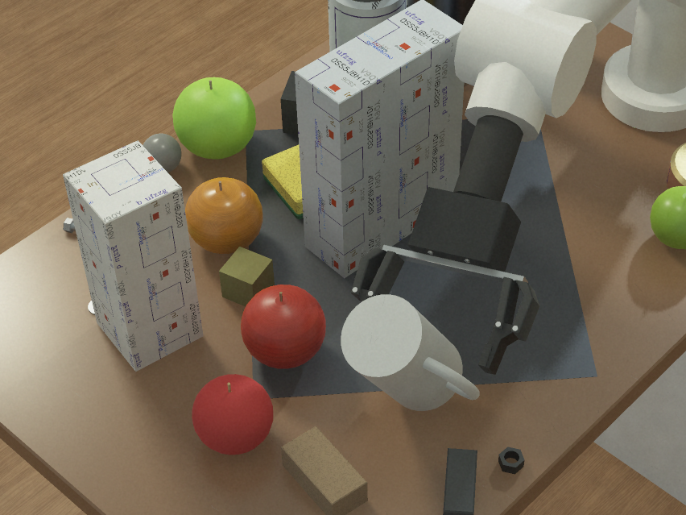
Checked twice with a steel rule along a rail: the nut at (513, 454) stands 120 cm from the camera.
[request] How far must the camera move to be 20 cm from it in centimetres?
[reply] 100
